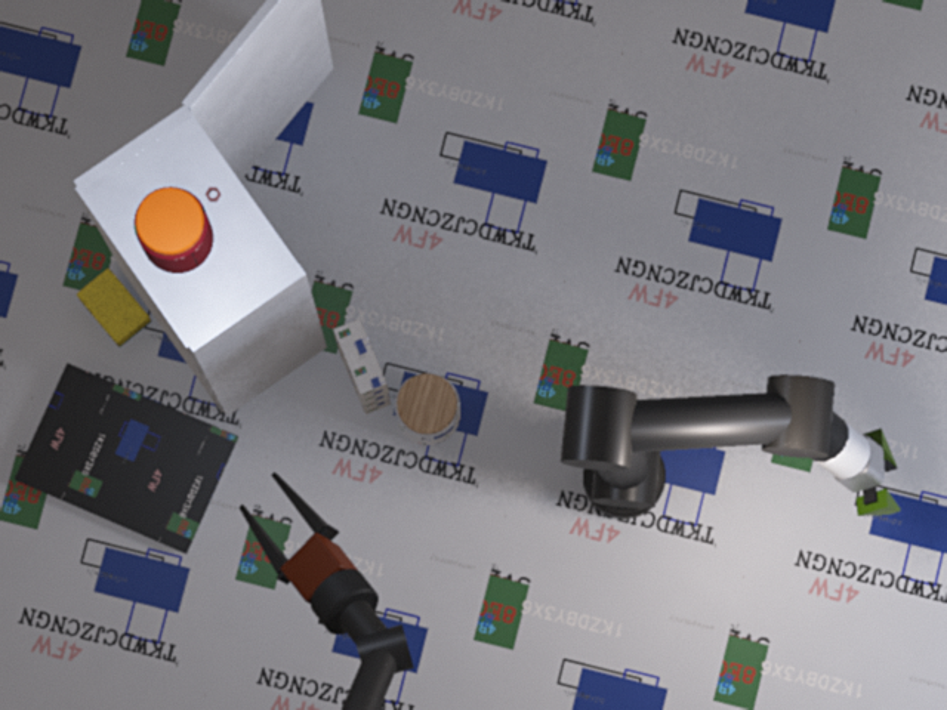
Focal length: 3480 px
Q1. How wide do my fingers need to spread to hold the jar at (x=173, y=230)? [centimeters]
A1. around 8 centimeters

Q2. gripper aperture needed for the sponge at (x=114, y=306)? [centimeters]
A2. around 5 centimeters

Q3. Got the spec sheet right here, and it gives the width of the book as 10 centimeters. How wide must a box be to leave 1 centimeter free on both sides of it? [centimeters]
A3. 12 centimeters

